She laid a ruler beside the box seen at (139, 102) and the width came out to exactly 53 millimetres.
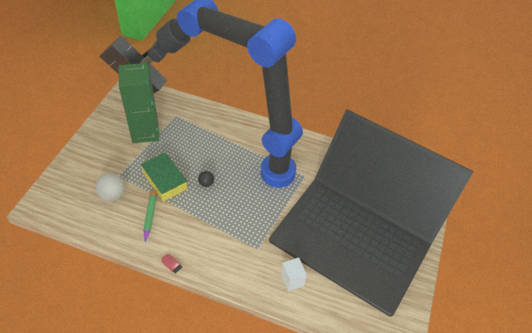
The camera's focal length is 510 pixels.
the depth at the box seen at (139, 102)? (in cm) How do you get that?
Actual size = 5.3 cm (from the question)
Endpoints: (123, 105), (154, 100)
Size in pixels = √((154 - 123)² + (105 - 100)²) = 31 px
Distance = focal length × actual size / size in pixels = 510 × 5.3 / 31 = 87.2 cm
